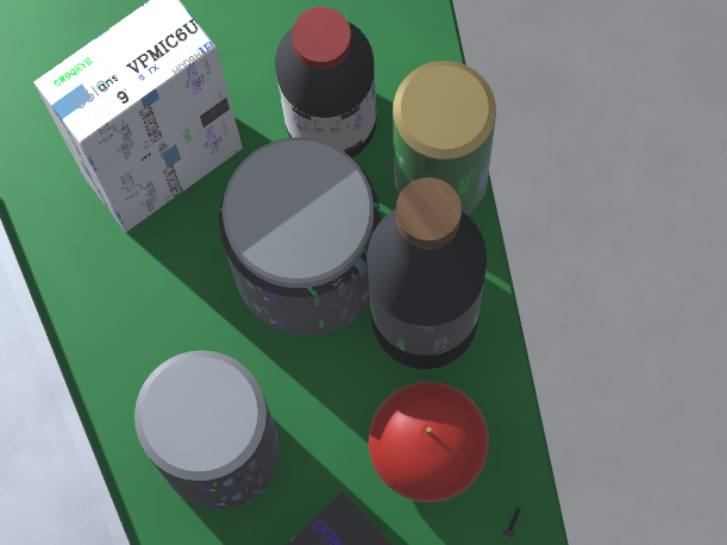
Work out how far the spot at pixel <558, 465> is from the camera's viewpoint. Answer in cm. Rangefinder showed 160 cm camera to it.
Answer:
It's 160 cm.
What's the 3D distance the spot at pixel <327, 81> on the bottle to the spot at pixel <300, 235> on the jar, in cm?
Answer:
It comes to 7.5 cm.
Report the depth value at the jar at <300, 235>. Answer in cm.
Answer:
That's 96.2 cm.
